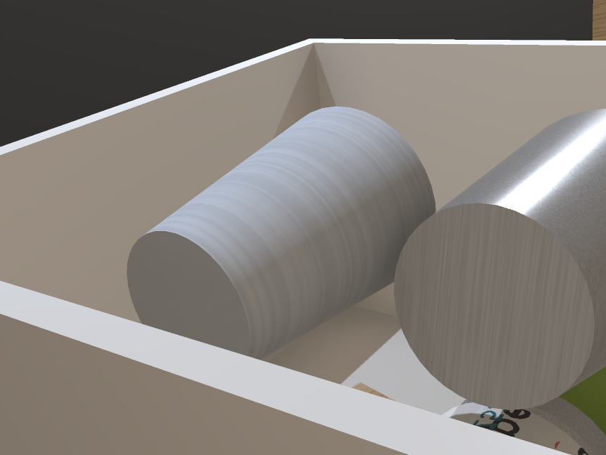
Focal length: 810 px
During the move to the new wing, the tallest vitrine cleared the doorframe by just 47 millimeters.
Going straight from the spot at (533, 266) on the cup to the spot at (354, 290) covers 54 millimeters.
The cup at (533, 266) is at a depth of 216 millimeters.
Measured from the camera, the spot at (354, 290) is 242 millimeters away.
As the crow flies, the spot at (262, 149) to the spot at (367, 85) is 208 millimeters.
